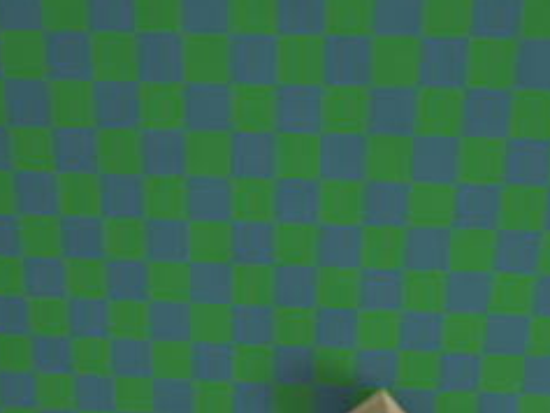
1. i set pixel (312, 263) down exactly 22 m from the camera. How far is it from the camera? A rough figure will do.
Roughly 22 centimeters. The 22 m figure must have the wrong number or unit.
